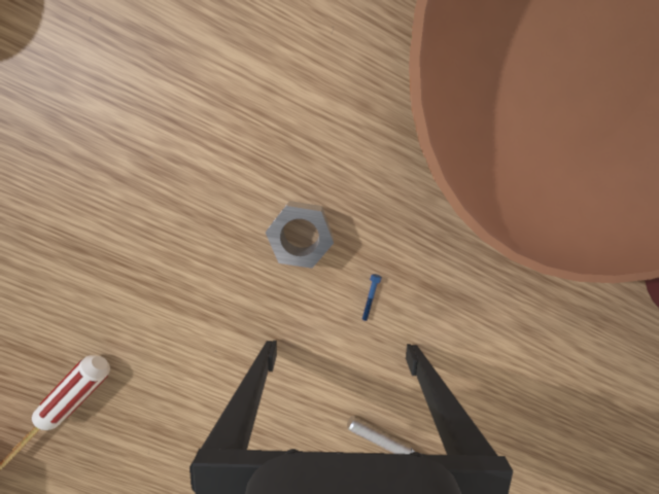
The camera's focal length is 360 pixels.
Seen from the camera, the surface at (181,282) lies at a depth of 17cm.
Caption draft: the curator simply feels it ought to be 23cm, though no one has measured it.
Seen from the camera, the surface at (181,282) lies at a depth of 17cm.
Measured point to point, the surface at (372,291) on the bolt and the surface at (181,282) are 9cm apart.
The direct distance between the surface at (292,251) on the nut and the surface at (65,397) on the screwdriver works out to 13cm.
